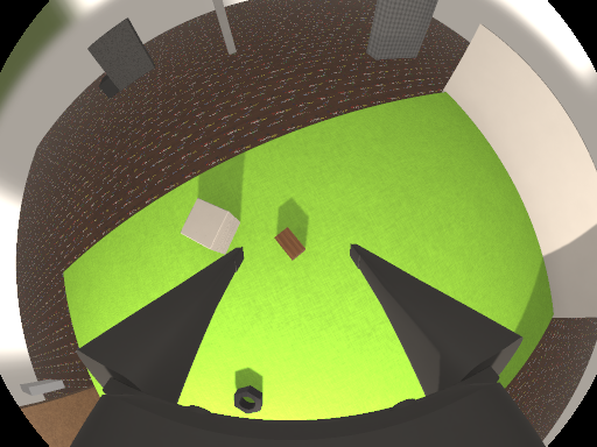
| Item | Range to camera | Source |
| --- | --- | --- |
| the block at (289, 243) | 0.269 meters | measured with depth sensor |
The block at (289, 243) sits 0.269 meters from the camera.
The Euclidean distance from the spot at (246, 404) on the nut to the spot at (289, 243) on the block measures 0.254 meters.
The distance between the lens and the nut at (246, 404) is 0.218 meters.
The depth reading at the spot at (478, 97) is 0.297 meters.
